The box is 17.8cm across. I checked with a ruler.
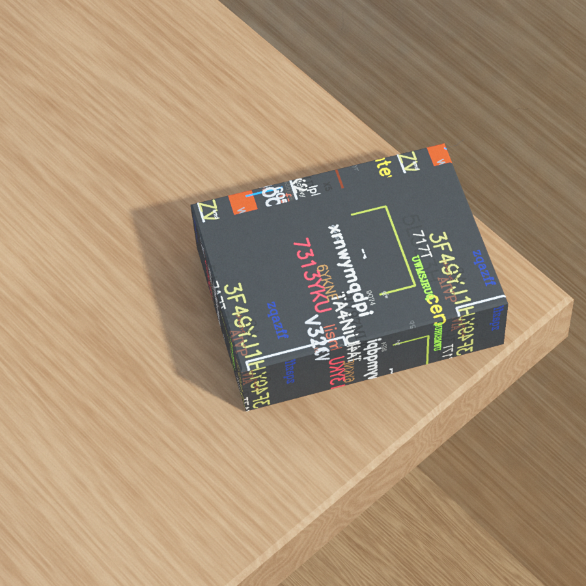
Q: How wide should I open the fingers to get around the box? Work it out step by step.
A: Physical size = 17.8 cm, as given
So the width is 17.8 cm.
